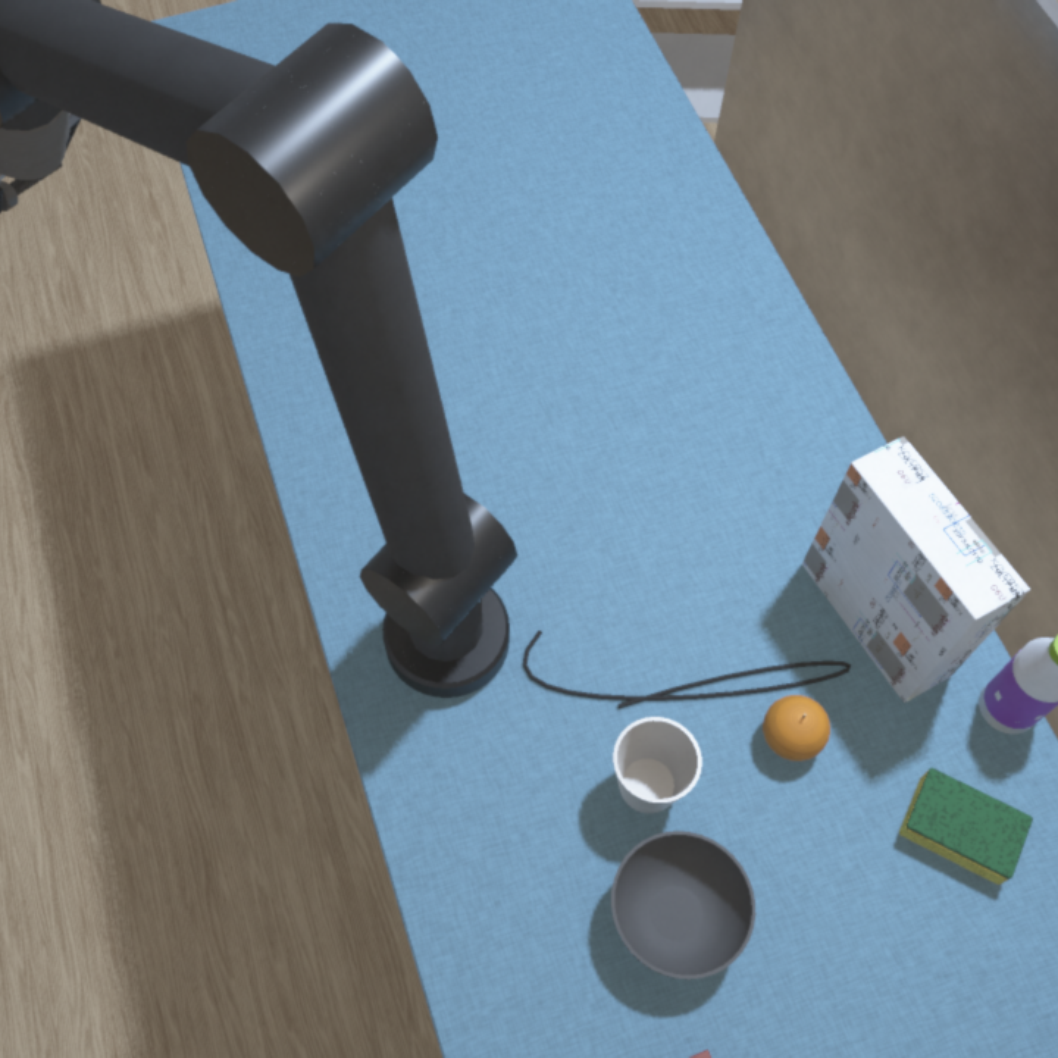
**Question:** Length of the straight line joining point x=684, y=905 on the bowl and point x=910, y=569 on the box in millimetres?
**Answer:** approximately 356mm

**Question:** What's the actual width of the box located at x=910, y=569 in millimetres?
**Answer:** approximately 182mm

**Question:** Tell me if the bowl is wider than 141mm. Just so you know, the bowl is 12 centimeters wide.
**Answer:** no

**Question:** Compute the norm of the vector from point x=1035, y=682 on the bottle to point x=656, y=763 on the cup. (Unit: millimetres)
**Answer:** approximately 334mm

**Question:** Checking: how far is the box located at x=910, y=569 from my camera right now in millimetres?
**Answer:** approximately 1029mm

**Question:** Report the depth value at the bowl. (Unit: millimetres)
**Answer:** approximately 1062mm

